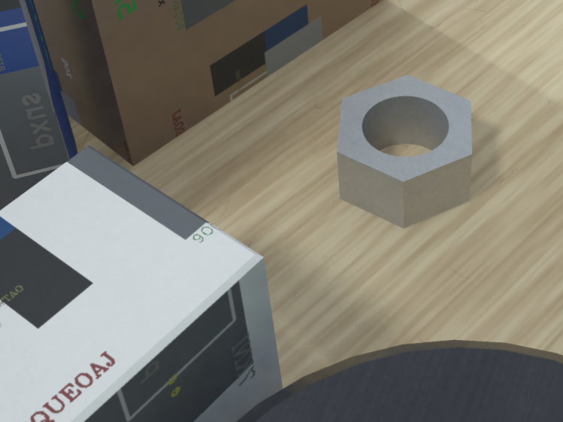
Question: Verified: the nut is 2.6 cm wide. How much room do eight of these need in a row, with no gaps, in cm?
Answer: 20.8 cm

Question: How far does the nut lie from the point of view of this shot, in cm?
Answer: 23.3 cm

